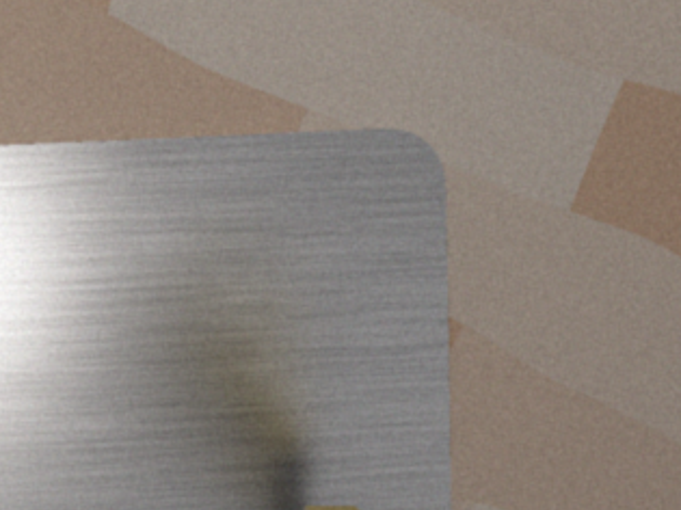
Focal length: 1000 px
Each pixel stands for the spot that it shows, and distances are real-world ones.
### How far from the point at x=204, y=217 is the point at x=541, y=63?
roughly 0.056 m

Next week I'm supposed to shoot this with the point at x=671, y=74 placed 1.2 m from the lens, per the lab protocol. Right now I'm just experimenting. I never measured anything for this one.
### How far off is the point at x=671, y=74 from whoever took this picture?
roughly 0.165 m

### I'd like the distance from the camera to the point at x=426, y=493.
roughly 0.164 m

